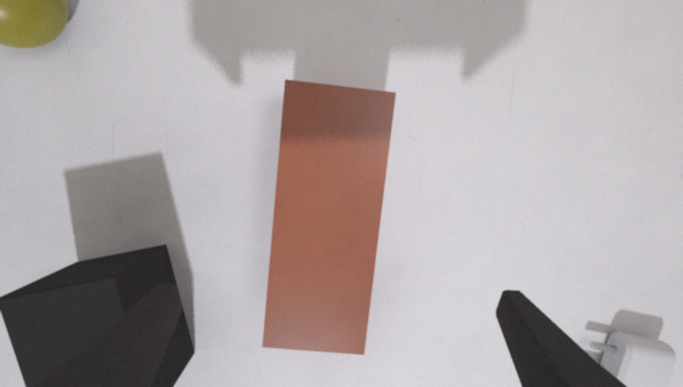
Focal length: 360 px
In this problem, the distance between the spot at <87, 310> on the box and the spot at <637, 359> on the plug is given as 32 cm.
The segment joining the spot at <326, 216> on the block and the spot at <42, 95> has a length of 18.5 cm.
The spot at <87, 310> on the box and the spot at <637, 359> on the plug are 32 cm apart.
